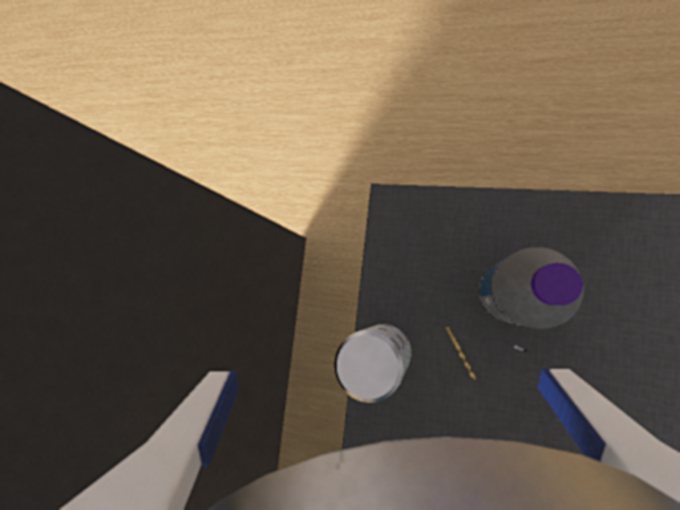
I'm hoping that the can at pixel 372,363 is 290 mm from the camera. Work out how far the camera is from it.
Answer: 351 mm
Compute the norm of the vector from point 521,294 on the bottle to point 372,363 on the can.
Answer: 144 mm
